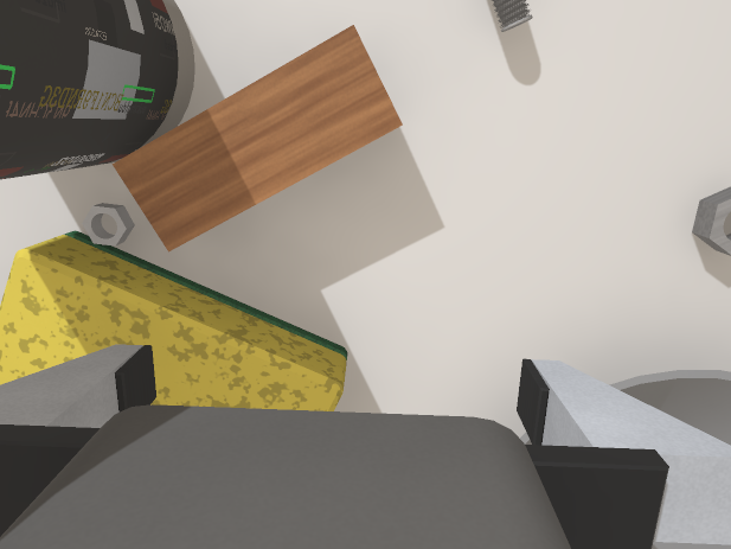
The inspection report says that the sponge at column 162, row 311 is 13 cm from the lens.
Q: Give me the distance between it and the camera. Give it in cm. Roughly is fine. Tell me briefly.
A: You said it's 13 cm.
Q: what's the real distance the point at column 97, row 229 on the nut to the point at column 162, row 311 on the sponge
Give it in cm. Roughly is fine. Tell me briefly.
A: Straight line: 4 cm.
